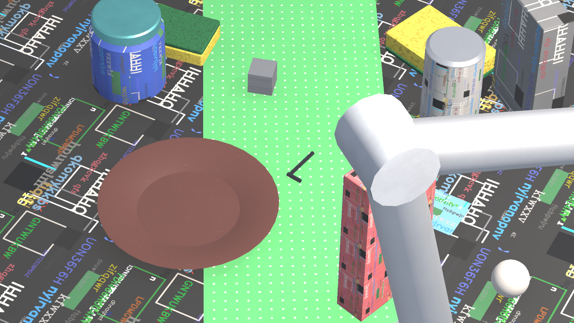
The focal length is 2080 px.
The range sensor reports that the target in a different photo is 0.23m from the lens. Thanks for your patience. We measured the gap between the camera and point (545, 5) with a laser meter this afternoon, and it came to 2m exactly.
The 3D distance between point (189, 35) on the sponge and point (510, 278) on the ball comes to 0.46m.
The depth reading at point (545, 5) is 2m.
